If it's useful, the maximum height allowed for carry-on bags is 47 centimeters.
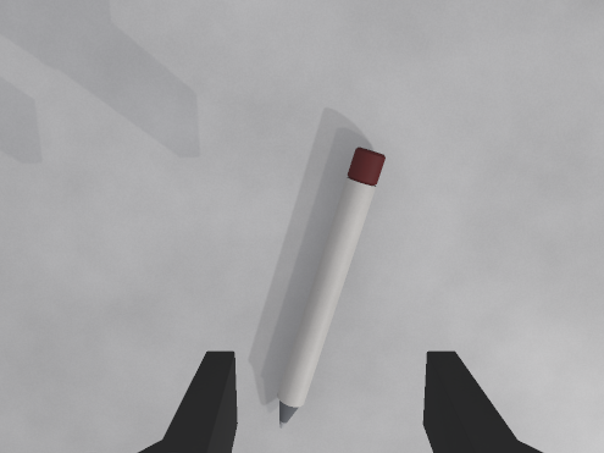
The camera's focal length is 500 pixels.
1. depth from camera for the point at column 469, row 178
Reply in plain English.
The camera depth at the point at column 469, row 178 is 21.9 centimeters.
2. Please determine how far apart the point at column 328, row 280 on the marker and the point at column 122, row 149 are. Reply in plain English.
Between the point at column 328, row 280 on the marker and the point at column 122, row 149, the distance is 10.4 centimeters.
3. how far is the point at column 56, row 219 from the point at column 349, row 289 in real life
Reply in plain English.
The distance from the point at column 349, row 289 to the point at column 56, row 219 is 13.3 centimeters.
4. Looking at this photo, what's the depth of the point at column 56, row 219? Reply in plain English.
The camera depth at the point at column 56, row 219 is 21.8 centimeters.
